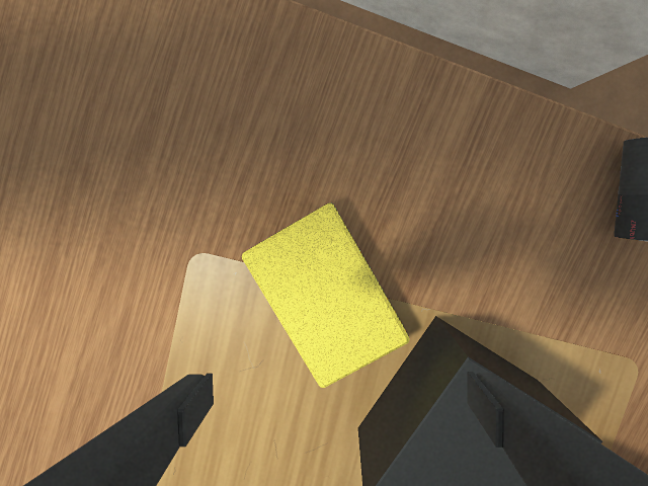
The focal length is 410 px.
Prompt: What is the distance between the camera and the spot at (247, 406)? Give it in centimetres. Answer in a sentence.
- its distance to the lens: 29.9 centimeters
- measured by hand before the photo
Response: Seen from the camera, the spot at (247, 406) lies at a depth of 29.9 cm.

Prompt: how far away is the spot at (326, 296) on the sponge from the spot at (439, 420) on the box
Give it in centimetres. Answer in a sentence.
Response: The vector from the spot at (439, 420) on the box to the spot at (326, 296) on the sponge has a length of 9.5 cm.

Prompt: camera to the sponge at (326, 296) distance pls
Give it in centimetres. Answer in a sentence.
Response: The sponge at (326, 296) has a depth from the camera of 25.9 cm.

